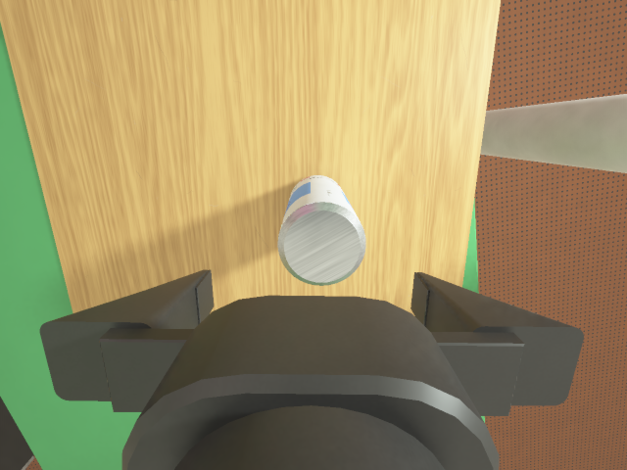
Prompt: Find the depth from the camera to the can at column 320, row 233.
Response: 0.194 m

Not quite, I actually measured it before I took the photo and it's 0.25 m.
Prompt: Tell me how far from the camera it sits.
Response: 0.25 m

